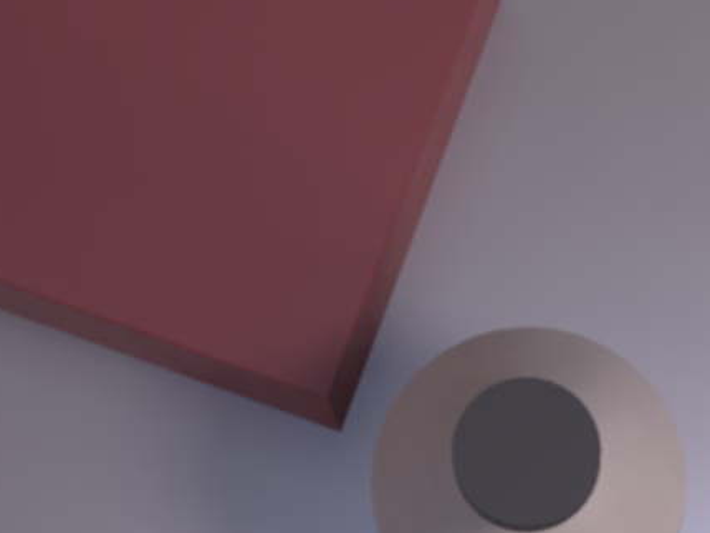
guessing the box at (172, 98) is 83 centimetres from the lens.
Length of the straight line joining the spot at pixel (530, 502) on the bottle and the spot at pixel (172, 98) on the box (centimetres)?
18 centimetres
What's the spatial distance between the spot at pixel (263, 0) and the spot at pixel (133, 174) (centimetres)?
5 centimetres
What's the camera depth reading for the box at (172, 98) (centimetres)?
105 centimetres
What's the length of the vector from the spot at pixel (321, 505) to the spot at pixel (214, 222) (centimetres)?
9 centimetres
